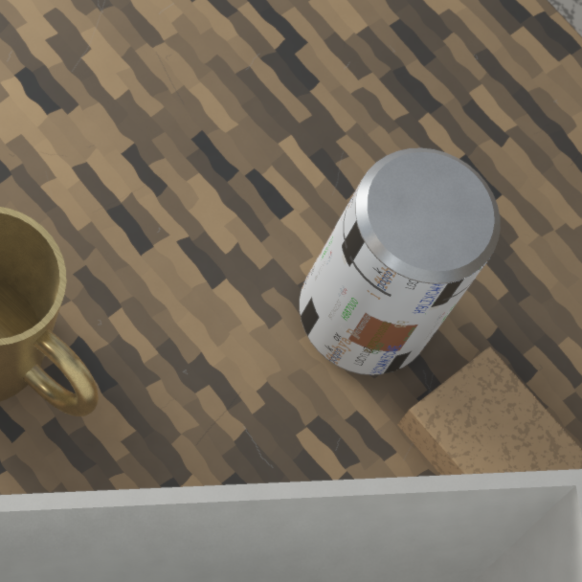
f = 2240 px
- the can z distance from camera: 975 mm
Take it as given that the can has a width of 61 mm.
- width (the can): 61 mm
